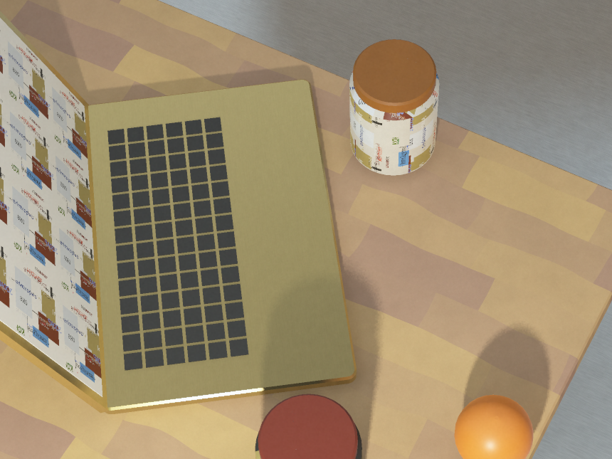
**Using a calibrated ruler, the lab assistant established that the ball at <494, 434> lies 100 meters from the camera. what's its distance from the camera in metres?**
About 1.27 meters, going by the photo. Is 100 meters a typo?

